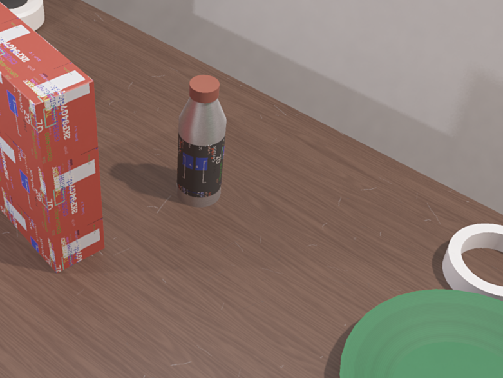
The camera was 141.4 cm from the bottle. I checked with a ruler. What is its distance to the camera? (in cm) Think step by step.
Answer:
Depth ≈ 141.4 cm (as stated)
Answer: 141.4 cm
